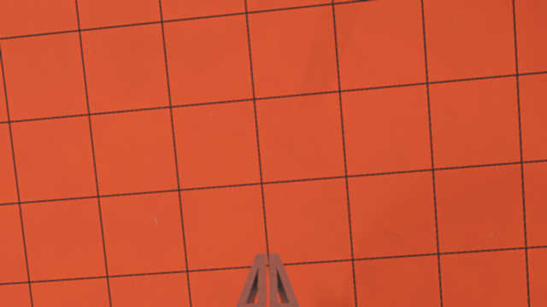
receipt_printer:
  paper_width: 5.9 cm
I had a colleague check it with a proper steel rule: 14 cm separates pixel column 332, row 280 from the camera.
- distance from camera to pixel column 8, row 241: 14.5 cm
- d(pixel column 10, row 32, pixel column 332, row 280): 16.7 cm
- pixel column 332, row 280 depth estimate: 14 cm
